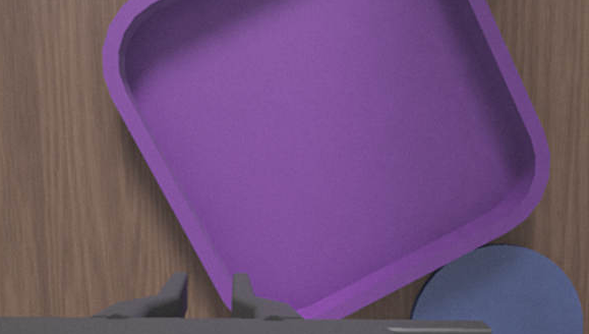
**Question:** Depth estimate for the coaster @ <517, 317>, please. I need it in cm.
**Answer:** 30.1 centimeters, roughly.

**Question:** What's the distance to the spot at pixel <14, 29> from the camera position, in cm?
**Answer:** That's 25.6 centimeters.

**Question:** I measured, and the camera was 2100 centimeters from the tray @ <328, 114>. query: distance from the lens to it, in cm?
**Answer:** Roughly 27.9 centimeters. The 2100 centimeters figure must have the wrong number or unit.

